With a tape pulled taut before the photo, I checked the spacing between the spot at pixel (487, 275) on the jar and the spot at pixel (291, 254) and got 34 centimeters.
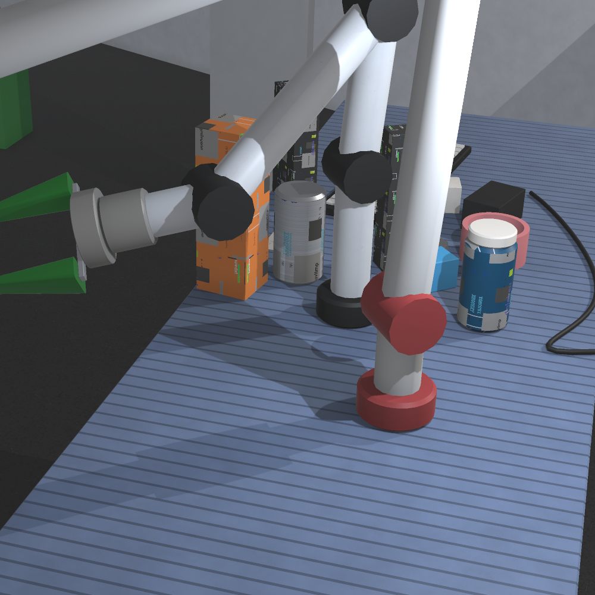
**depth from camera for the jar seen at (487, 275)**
177.9 centimeters.

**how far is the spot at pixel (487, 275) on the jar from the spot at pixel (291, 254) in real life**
34 centimeters.

